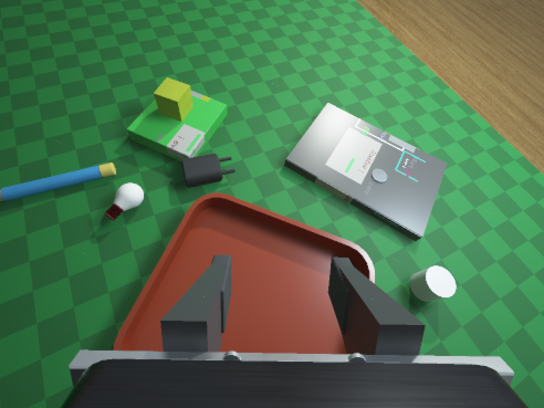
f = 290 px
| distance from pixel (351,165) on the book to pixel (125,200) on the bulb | 27 centimetres |
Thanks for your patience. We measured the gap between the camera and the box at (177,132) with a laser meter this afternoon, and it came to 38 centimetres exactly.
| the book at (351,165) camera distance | 40 centimetres |
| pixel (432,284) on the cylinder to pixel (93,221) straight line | 39 centimetres |
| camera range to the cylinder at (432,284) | 32 centimetres |
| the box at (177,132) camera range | 38 centimetres |
